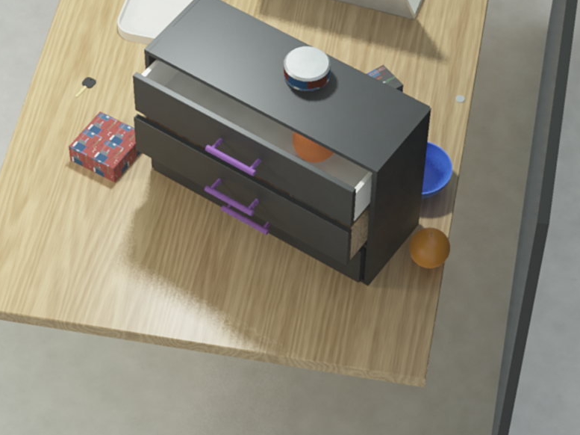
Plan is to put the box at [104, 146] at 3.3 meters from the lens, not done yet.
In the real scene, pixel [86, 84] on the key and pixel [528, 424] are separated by 1.22 meters, point to point.
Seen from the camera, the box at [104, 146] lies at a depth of 3.89 meters.
